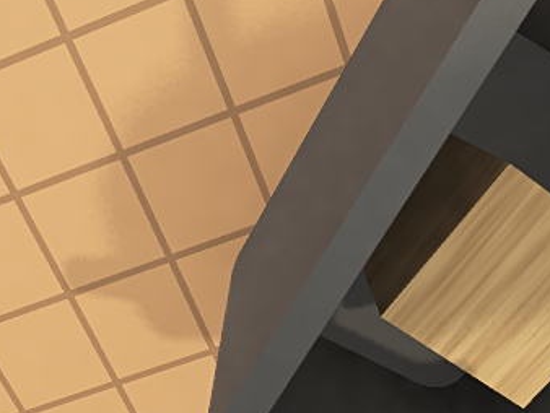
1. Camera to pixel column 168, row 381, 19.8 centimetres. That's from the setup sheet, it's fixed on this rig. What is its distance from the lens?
19.8 centimetres
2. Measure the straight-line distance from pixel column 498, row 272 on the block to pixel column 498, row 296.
0.7 centimetres
